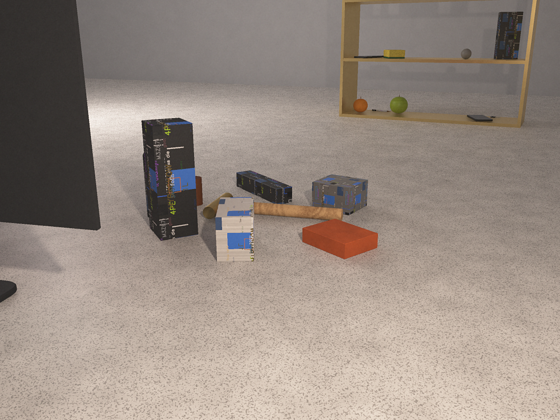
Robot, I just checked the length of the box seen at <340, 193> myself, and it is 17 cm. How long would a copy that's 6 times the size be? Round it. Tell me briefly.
That would be 102 cm.
